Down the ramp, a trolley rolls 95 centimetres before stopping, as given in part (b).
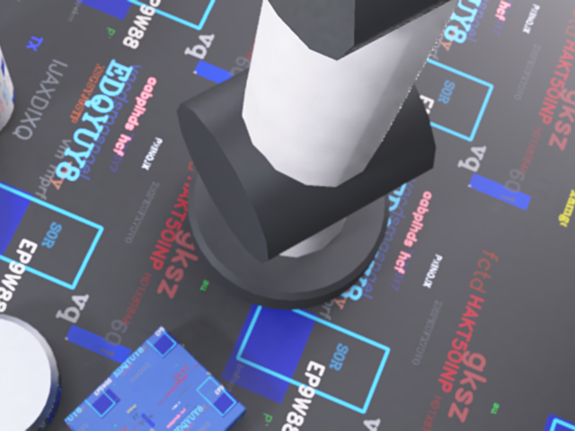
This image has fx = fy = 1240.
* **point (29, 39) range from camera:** 84.7 centimetres
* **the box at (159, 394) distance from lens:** 75.2 centimetres
